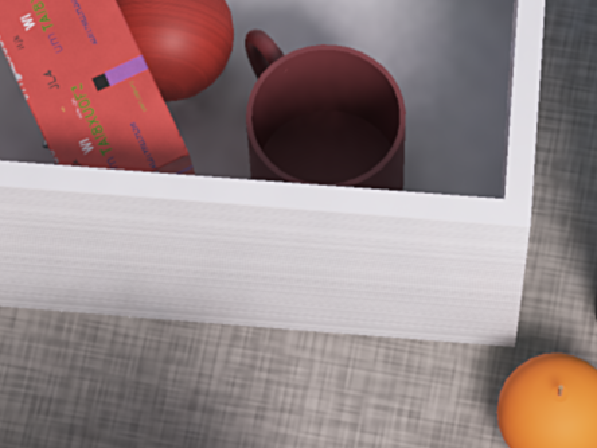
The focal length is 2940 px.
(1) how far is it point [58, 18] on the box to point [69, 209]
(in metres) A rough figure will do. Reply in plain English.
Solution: Straight-line distance, point [58, 18] on the box to point [69, 209]: 0.1 m.
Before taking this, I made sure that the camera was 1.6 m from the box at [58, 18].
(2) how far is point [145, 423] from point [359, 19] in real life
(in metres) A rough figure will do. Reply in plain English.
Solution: Measured in 3D, the distance from point [359, 19] to point [145, 423] is 0.3 m.
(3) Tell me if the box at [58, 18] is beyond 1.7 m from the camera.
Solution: No.
